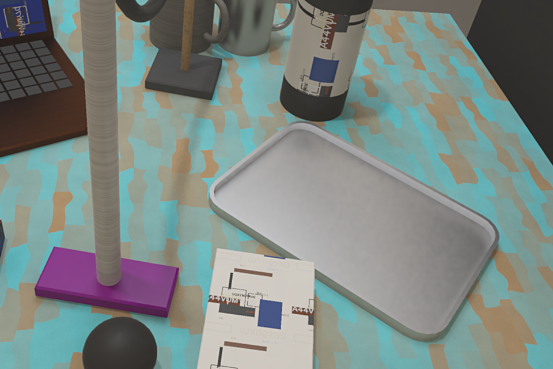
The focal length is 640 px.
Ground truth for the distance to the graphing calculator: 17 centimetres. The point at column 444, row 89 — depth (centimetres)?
94 centimetres

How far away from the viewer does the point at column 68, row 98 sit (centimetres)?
78 centimetres

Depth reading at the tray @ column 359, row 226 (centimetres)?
71 centimetres

